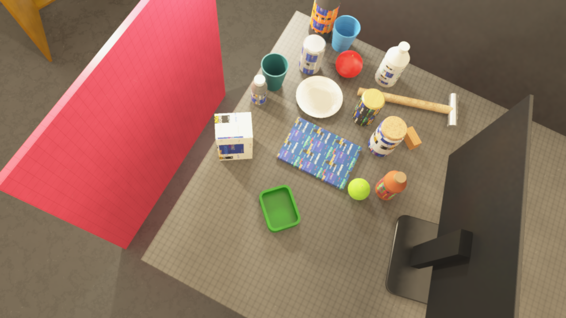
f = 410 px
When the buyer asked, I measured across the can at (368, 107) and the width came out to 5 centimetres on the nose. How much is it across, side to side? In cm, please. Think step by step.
Physical size ≈ 5.0 cm (given)
Answer: 5.0 cm
